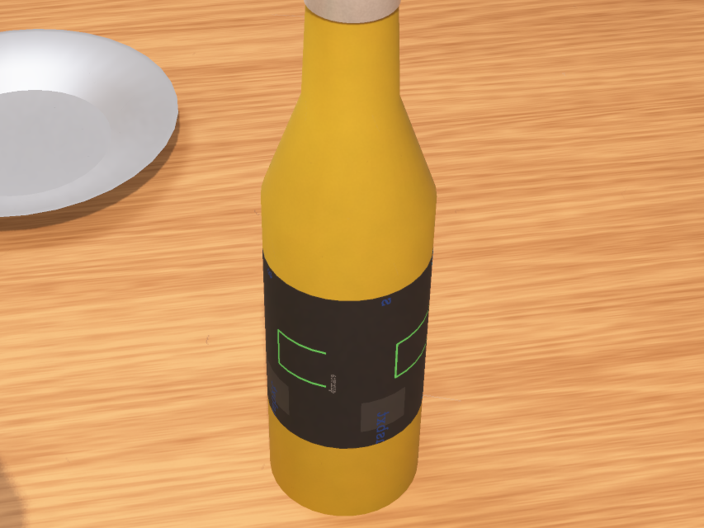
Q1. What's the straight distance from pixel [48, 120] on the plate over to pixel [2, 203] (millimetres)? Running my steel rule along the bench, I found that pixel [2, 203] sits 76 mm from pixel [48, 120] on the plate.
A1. 76 millimetres

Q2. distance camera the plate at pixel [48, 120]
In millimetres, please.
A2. 713 millimetres

